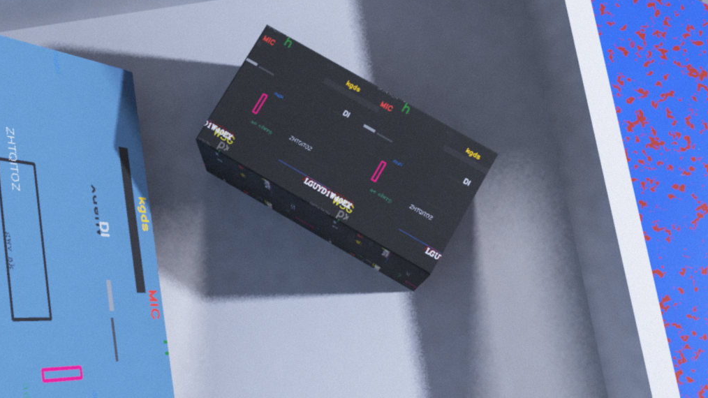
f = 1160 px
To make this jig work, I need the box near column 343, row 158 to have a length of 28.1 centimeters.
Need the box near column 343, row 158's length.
close to 12.2 centimeters
